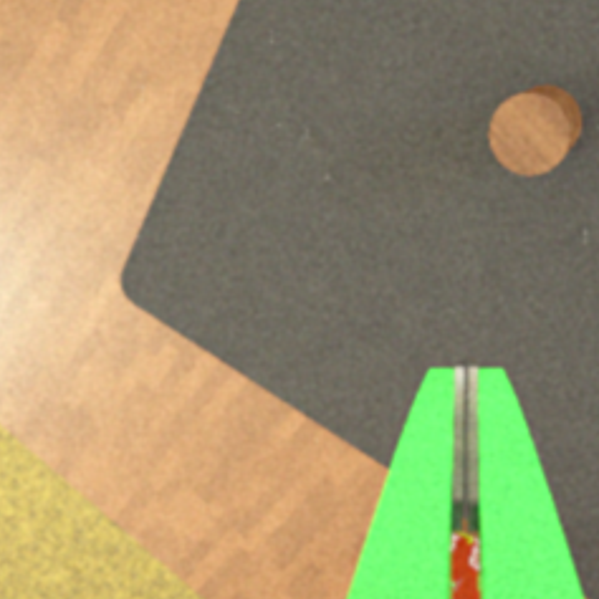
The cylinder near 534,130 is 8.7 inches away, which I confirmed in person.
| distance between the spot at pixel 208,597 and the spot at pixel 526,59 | 9.7 inches |
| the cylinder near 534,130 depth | 8.7 inches |
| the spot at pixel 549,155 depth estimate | 8.7 inches |
